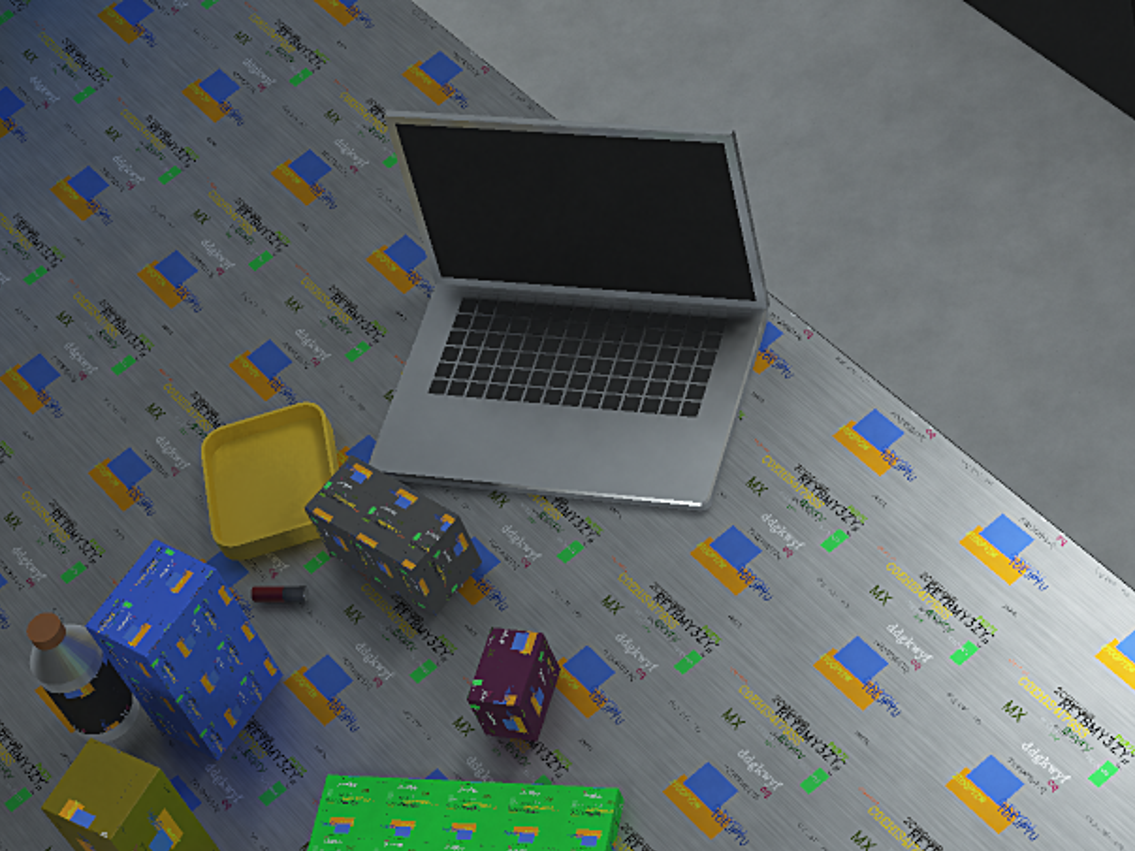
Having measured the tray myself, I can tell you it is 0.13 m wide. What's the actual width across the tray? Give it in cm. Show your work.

Physical size ≈ 13.0 cm (as stated)
No estimate is needed, so the answer is 13.0 cm.
